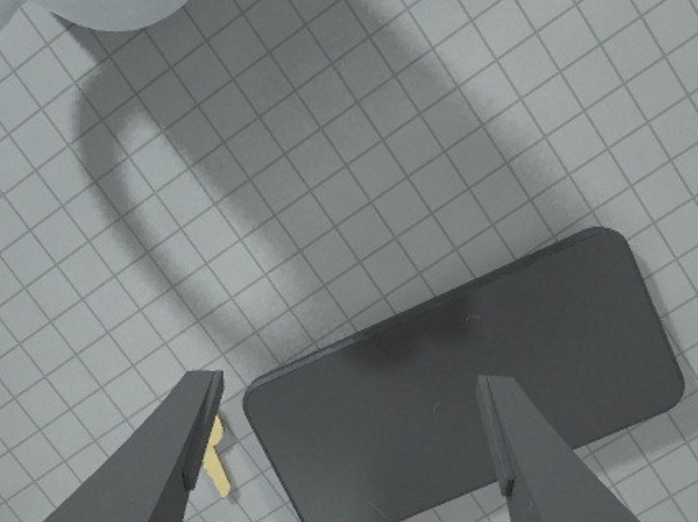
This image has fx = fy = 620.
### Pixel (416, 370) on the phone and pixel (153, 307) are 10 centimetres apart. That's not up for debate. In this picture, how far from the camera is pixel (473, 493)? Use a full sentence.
The camera sees pixel (473, 493) at a depth of 24 centimetres.

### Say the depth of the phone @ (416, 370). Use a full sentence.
The camera is separated from the phone @ (416, 370) by 22 centimetres.

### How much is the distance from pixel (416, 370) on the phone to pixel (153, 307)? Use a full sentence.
In the real scene, pixel (416, 370) on the phone and pixel (153, 307) are separated by 10 centimetres, point to point.

